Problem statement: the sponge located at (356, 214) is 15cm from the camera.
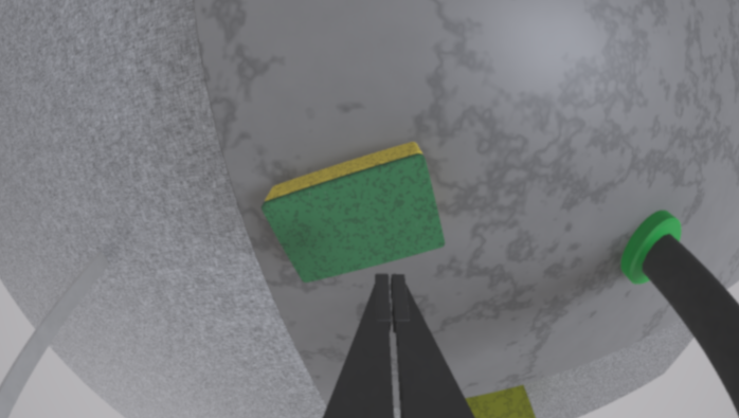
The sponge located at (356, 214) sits 15cm from the camera.
